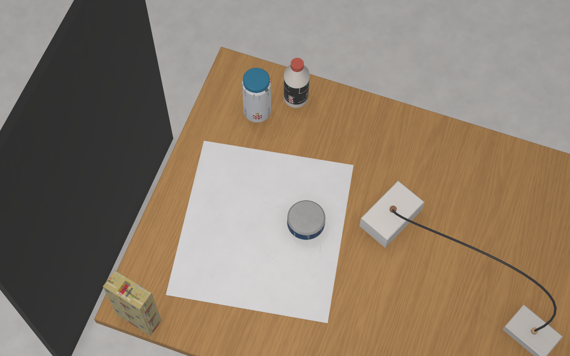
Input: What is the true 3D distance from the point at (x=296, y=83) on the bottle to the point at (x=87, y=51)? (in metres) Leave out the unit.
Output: 0.47
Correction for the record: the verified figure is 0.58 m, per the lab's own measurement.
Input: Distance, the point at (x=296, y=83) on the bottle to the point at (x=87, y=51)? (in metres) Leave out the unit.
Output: 0.58
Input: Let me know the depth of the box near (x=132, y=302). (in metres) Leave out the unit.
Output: 2.23
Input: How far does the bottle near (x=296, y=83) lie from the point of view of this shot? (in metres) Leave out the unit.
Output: 2.62
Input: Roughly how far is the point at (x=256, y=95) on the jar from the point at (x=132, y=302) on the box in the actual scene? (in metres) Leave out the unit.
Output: 0.69
